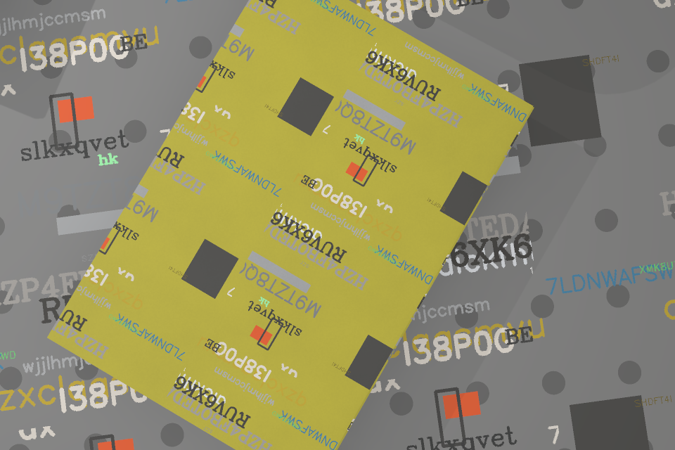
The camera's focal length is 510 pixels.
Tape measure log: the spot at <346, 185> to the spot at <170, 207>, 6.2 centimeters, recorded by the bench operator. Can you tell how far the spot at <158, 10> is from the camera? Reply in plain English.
Depth: 19.6 centimeters.
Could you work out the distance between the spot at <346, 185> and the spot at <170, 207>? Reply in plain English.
Straight line: 6.2 centimeters.
